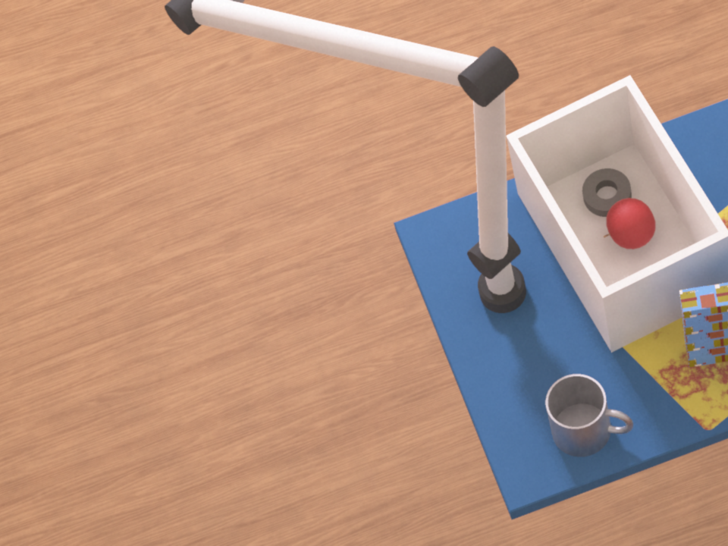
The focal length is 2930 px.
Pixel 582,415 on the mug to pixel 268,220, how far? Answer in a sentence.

Measured point to point, pixel 582,415 on the mug and pixel 268,220 are 1.34 m apart.

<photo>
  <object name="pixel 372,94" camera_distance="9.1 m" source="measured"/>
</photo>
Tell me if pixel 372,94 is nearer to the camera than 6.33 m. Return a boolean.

False

